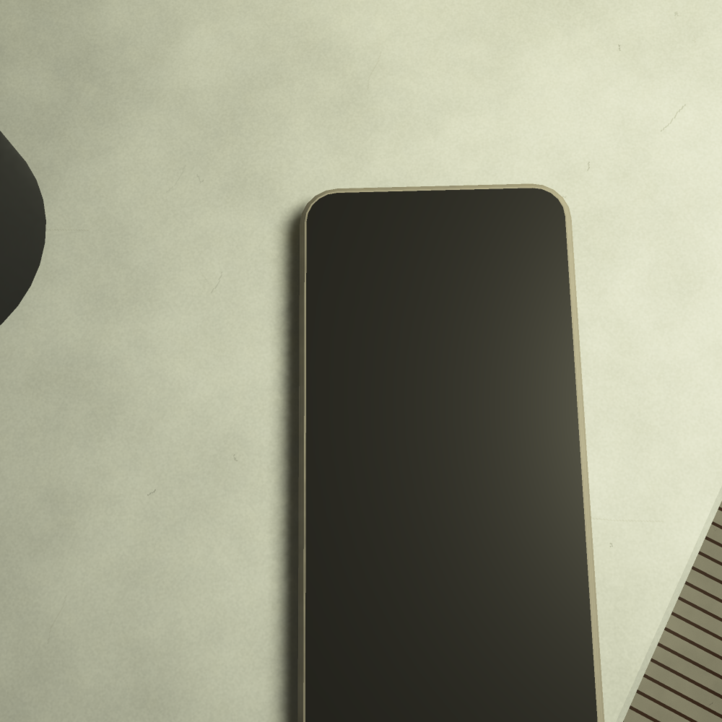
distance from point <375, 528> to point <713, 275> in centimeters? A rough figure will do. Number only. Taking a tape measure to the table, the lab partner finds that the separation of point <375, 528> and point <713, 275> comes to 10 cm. 10
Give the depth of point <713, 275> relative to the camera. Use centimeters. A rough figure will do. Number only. 24
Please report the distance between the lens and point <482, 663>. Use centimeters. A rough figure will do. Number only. 21
